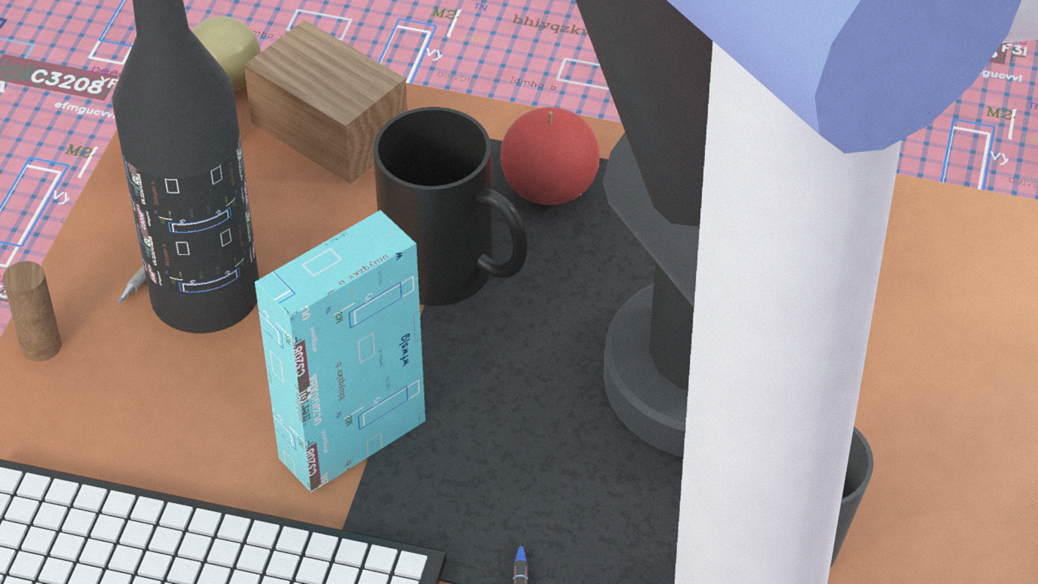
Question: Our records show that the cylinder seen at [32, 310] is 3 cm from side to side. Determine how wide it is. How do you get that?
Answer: True size ≈ 3.0 cm (given)
Answer: 3.0 cm
